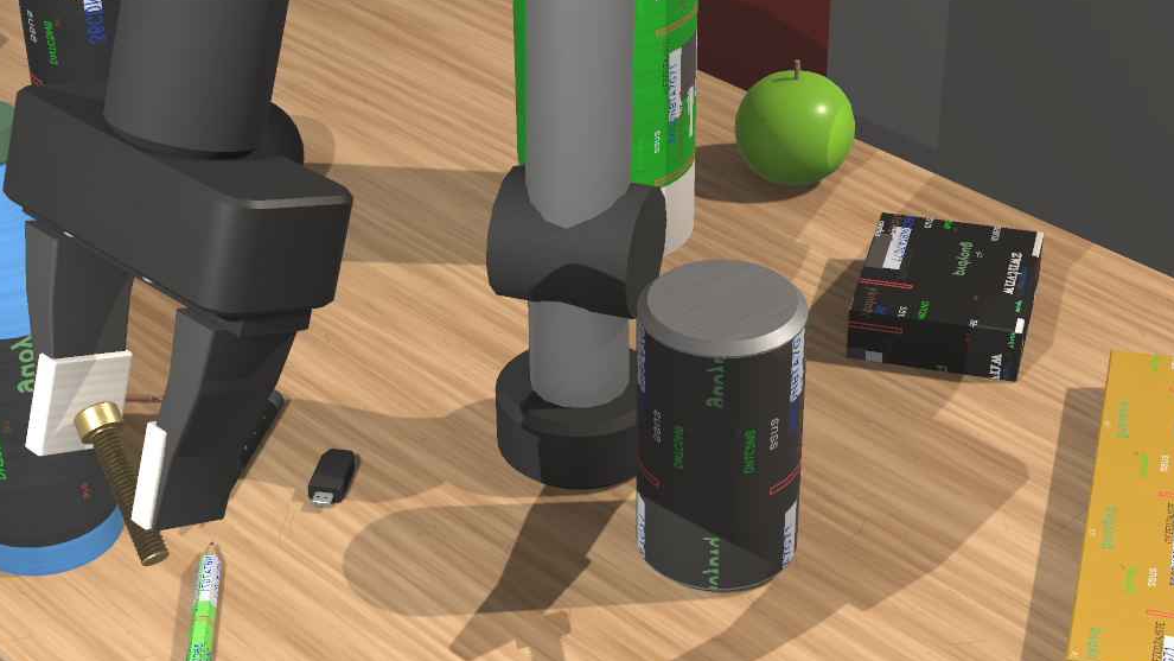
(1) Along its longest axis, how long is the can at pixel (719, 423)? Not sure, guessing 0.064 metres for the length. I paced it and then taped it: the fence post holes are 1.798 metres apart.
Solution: I'd put the can at pixel (719, 423) at 0.134 metres.
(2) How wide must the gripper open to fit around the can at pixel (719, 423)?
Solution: I'd estimate 0.064 metres.
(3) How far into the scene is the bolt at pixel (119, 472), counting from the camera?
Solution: The bolt at pixel (119, 472) sits about 0.63 metres away.
